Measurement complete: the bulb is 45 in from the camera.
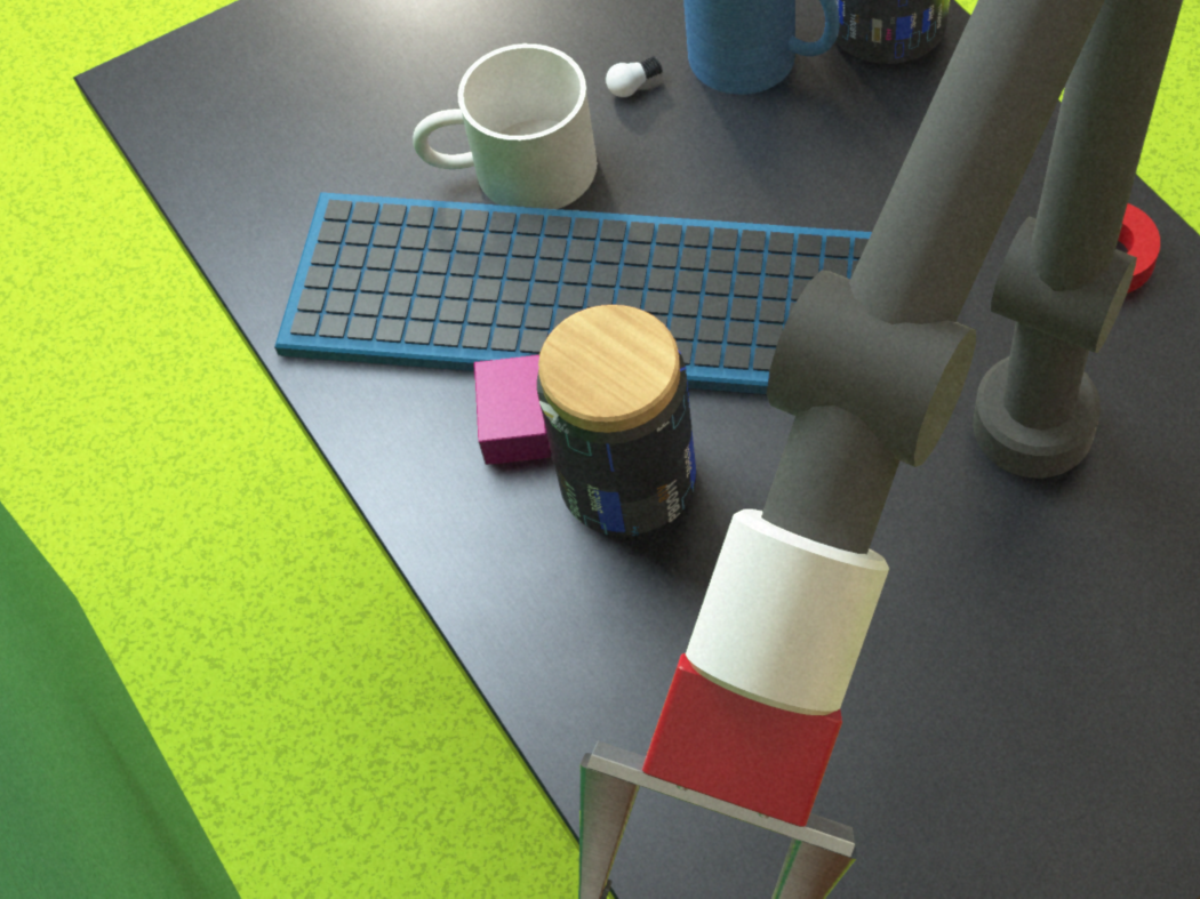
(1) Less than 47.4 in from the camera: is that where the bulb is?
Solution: yes
